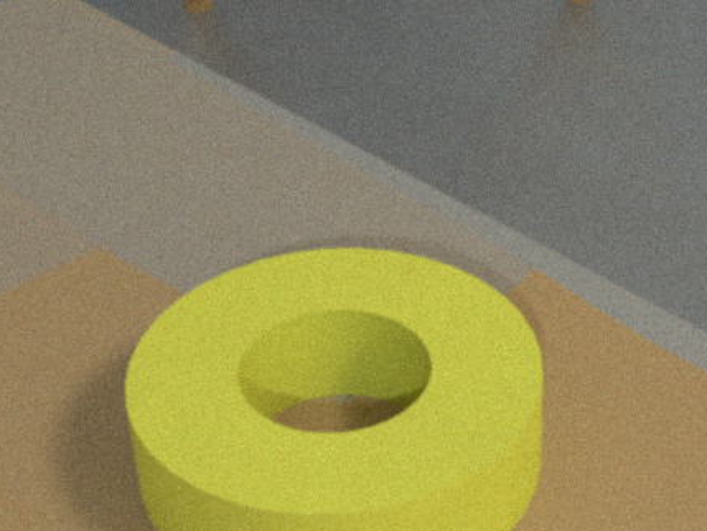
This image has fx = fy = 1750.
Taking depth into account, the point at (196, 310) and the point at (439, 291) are 42 mm apart.
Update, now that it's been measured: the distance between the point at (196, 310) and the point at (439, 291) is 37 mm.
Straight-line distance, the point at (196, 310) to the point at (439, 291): 37 mm.
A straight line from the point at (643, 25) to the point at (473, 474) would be 1301 mm long.
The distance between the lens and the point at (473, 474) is 235 mm.
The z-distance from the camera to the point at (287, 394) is 272 mm.
